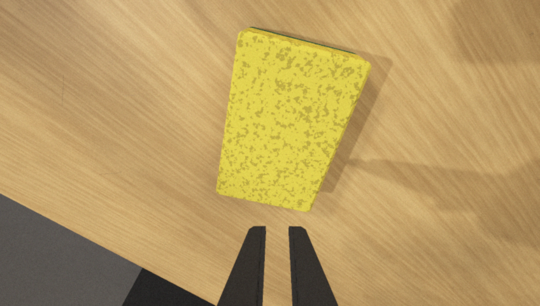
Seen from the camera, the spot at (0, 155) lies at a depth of 18.6 cm.
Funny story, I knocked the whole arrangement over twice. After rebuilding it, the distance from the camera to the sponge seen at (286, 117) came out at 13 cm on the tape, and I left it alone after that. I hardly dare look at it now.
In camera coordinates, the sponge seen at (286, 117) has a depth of 13 cm.
